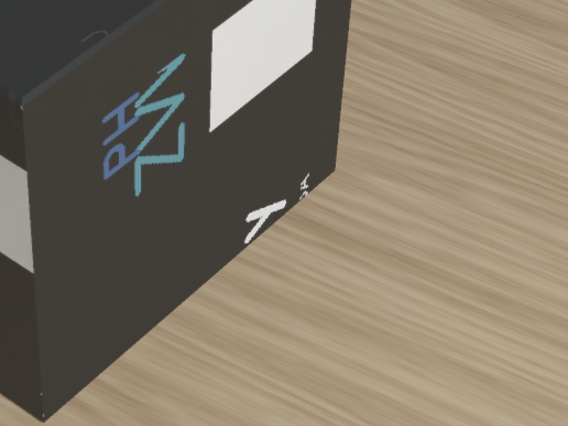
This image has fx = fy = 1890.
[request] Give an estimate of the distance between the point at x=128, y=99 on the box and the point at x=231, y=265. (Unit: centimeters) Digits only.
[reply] 6.6
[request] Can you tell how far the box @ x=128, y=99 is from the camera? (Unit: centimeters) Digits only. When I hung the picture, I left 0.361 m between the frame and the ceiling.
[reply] 29.7
